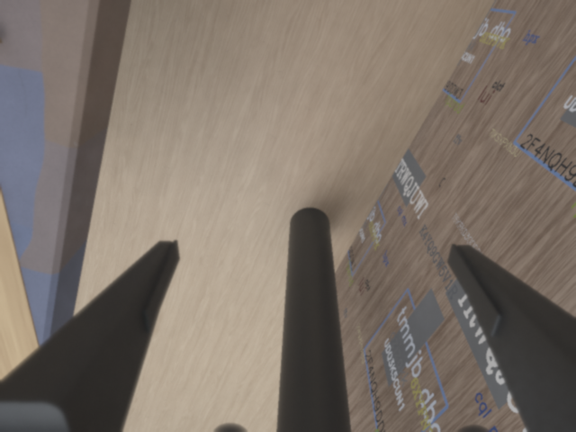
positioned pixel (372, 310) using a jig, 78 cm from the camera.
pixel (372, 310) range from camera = 78 cm
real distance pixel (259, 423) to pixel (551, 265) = 126 cm
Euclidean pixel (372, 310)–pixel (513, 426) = 39 cm
